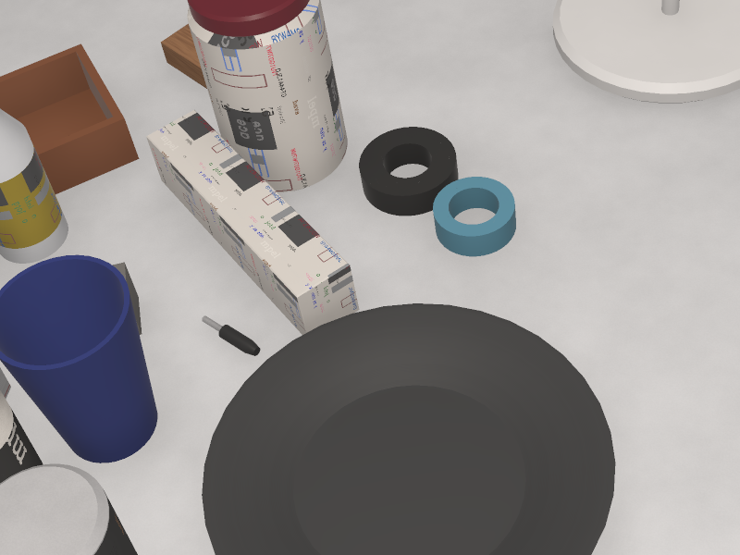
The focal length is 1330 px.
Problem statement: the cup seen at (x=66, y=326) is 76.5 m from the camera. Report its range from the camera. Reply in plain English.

That 76.5 m doesn't fit this picture. I'd estimate 76.5 centimetres.

